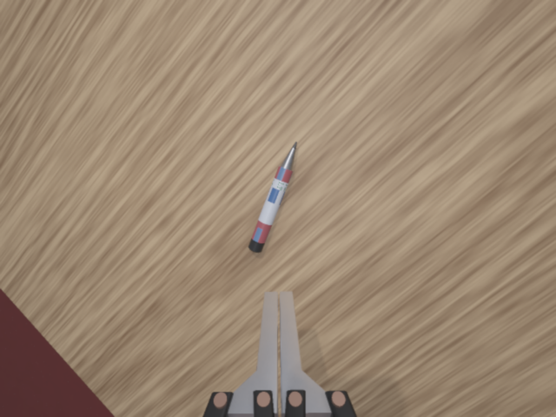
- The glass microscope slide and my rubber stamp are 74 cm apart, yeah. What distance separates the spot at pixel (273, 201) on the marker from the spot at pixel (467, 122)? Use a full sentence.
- The distance from the spot at pixel (273, 201) on the marker to the spot at pixel (467, 122) is 14.7 cm.
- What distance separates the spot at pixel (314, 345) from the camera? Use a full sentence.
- The spot at pixel (314, 345) sits 23.1 cm from the camera.
